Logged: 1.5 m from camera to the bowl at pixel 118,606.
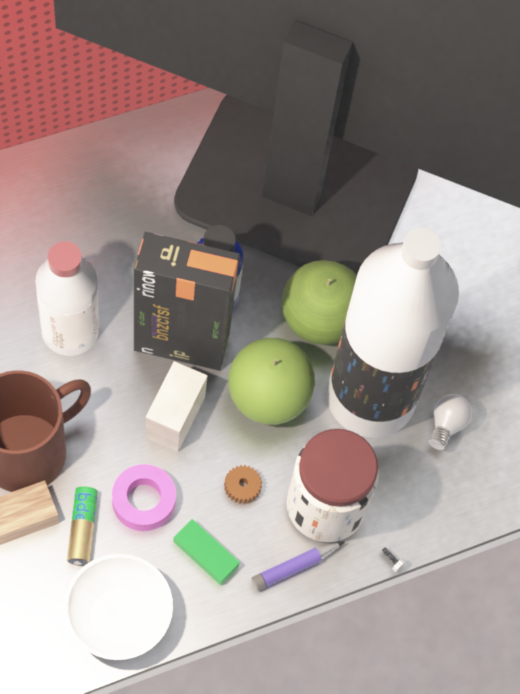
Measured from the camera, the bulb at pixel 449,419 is 1.57 m away.
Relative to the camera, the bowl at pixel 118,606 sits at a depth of 1.5 m.
